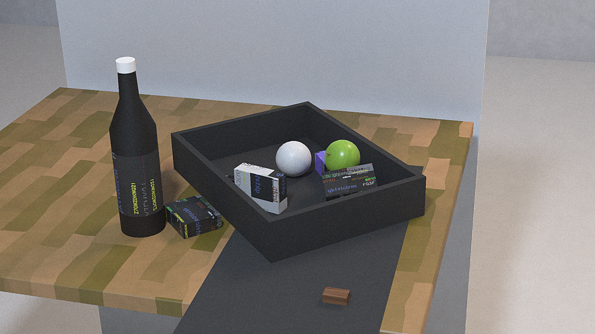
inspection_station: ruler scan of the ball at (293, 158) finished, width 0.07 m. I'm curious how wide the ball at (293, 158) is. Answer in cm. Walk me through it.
Physical span ≈ 7.0 cm (given)
There's nothing to calculate: the width is 7.0 cm.
